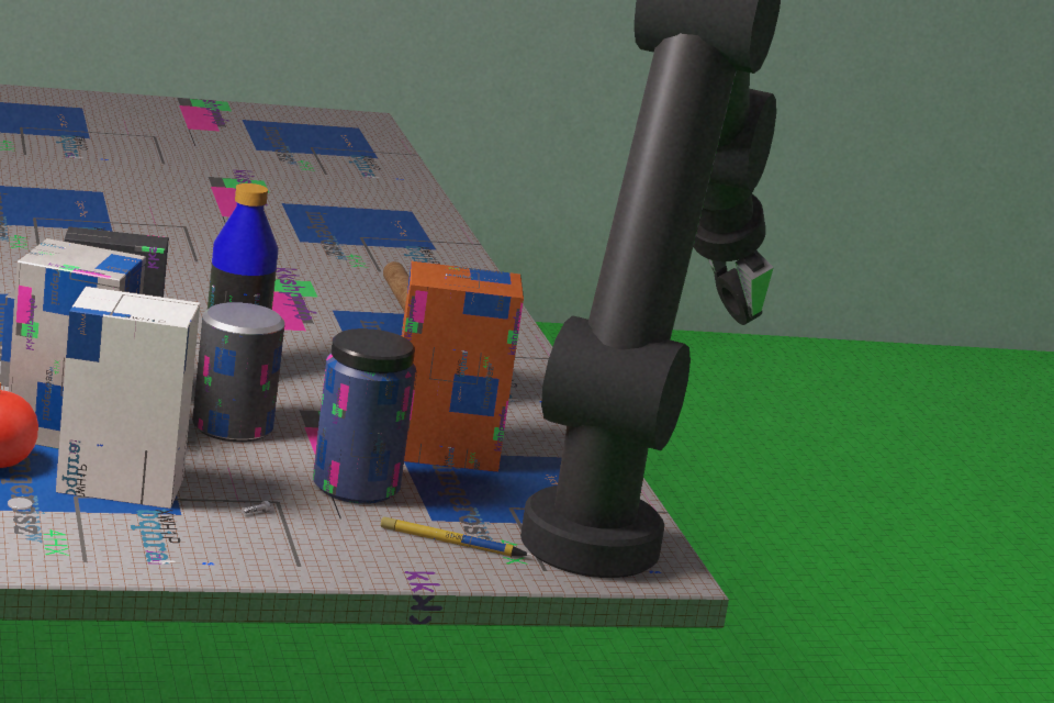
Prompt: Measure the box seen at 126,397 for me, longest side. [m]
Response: 0.17 m.

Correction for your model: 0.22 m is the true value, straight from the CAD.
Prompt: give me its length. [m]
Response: No need to estimate: it's 0.22 m.

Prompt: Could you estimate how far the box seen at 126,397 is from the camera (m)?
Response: It's 2.4 m away.

